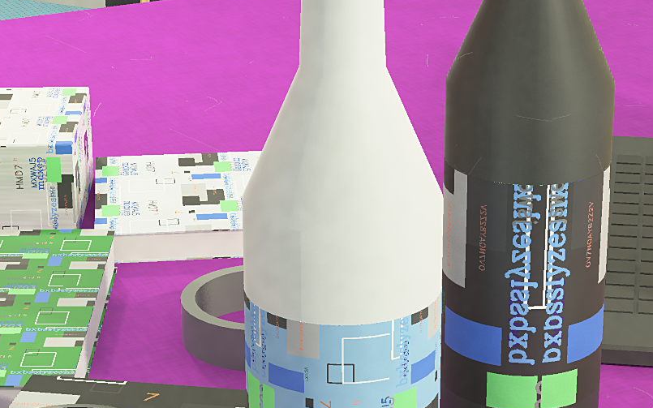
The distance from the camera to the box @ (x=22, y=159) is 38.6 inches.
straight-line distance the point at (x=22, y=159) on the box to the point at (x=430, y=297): 16.6 inches
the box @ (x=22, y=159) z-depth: 38.6 inches
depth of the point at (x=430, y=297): 23.9 inches
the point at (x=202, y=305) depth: 35.2 inches
